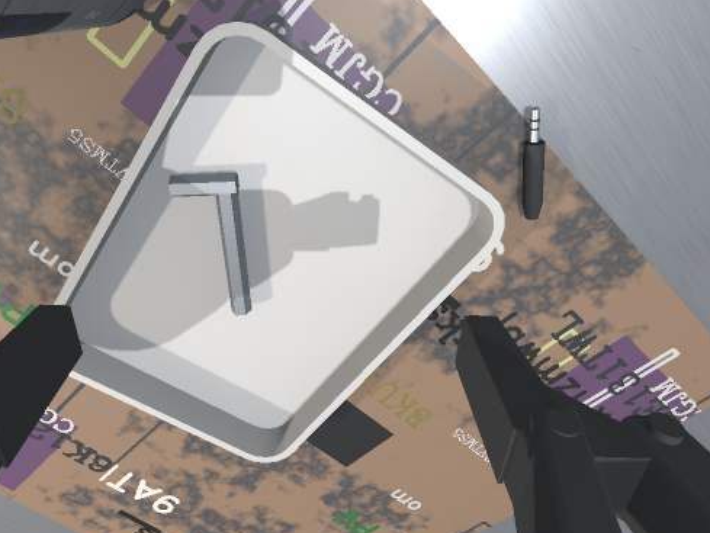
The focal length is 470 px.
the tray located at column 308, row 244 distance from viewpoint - 20.9 centimeters
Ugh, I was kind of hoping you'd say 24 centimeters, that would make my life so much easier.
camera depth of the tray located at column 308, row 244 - 20.9 centimeters
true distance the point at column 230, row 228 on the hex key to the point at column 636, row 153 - 17.3 centimeters
